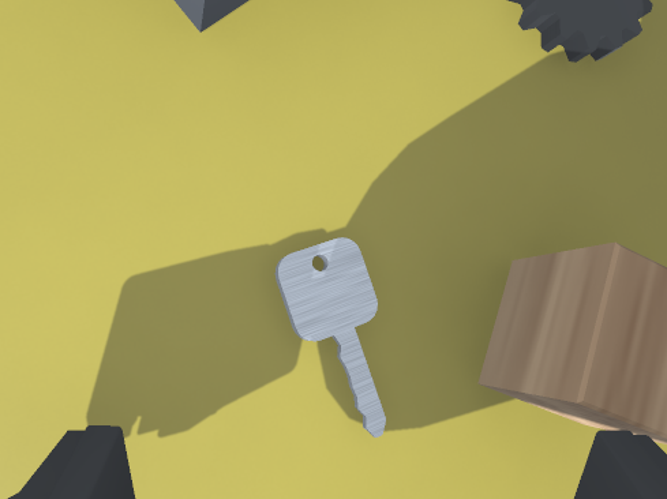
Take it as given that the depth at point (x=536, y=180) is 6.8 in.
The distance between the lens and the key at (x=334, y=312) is 5.5 in.
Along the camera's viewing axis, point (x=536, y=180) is 6.8 in out.
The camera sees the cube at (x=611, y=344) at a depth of 4.9 in.
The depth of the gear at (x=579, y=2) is 6.9 in.
